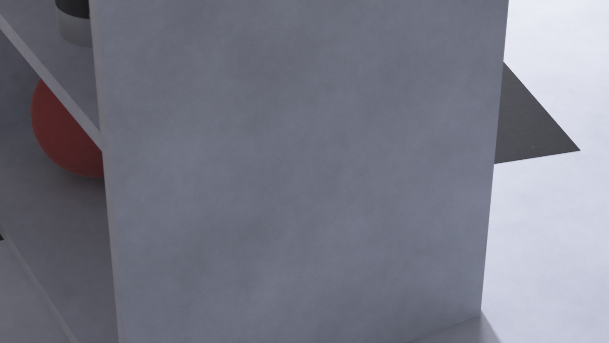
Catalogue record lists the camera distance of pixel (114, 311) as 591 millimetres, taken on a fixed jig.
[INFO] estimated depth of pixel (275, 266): 527 millimetres.
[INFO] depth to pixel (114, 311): 591 millimetres.
